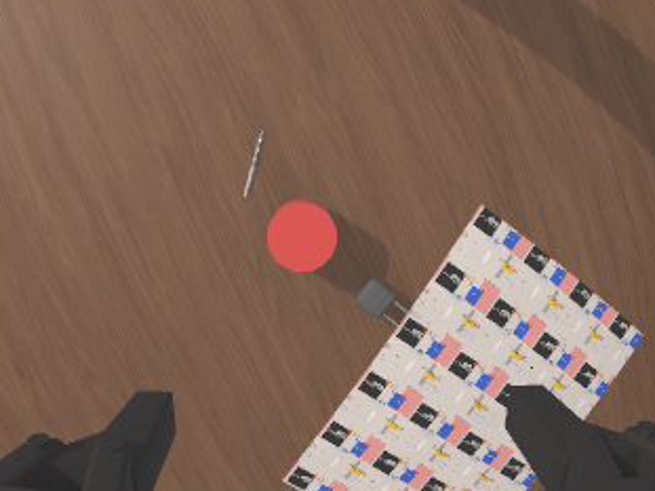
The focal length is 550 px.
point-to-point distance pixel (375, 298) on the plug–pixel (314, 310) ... 0.054 m
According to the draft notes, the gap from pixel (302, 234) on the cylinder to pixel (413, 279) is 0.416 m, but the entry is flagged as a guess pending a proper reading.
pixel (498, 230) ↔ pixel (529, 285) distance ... 0.056 m
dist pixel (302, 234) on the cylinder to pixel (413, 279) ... 0.109 m
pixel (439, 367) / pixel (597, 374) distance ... 0.157 m
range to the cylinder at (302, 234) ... 0.385 m
